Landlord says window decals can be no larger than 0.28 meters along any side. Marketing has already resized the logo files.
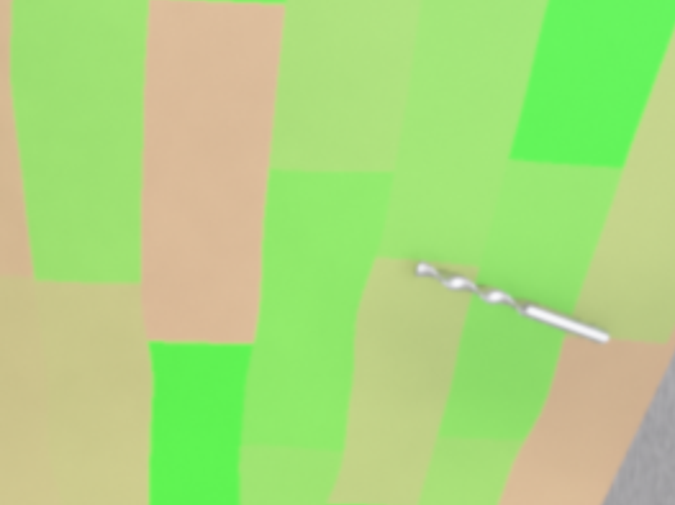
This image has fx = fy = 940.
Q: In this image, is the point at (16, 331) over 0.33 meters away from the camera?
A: Nope.
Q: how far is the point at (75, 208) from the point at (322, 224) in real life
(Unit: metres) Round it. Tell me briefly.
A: The distance is about 0.06 meters.
